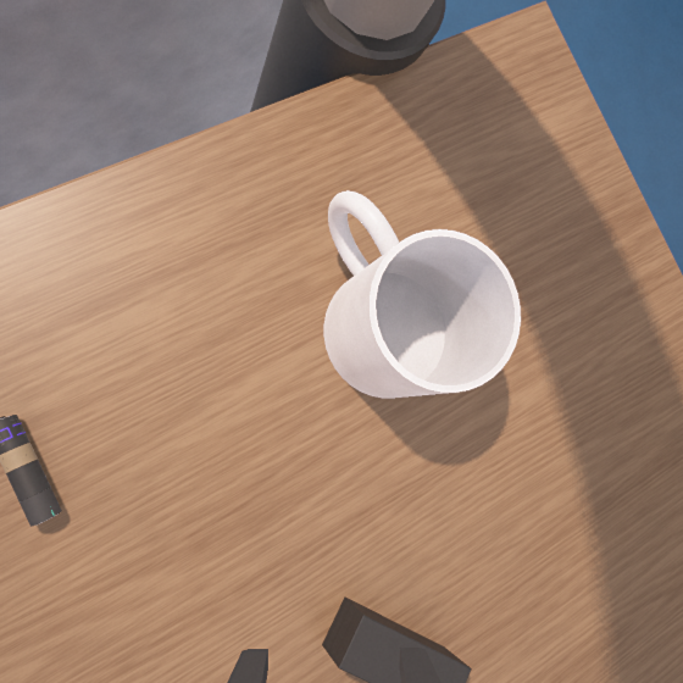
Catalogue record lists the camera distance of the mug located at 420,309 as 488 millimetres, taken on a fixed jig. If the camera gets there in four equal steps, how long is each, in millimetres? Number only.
122
